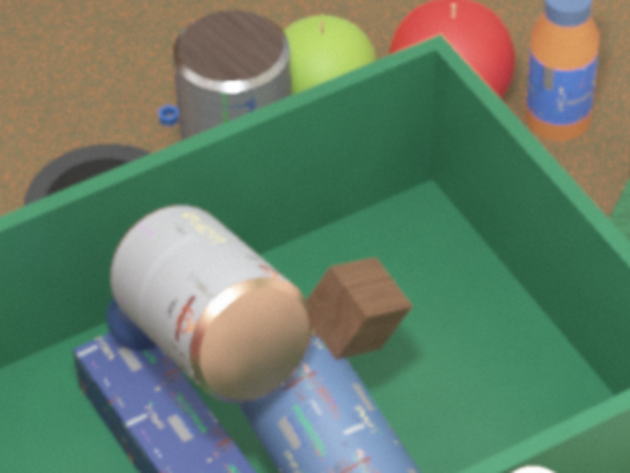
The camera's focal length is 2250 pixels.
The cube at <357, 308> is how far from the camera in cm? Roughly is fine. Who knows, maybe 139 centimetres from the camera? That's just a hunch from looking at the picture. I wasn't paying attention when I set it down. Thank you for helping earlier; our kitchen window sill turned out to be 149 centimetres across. 124 centimetres
